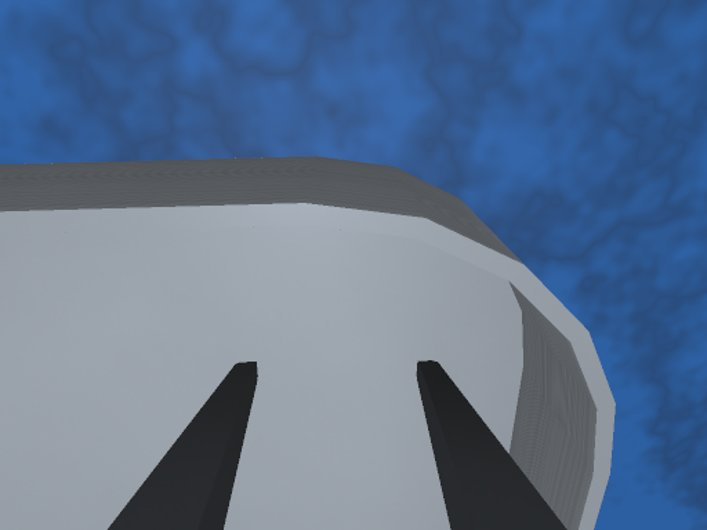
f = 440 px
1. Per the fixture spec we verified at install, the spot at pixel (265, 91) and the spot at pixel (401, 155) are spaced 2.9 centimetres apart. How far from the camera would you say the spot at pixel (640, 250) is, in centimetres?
9.9 centimetres
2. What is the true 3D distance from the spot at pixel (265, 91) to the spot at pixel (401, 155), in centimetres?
2.9 centimetres
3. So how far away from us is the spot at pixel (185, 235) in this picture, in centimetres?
9.1 centimetres
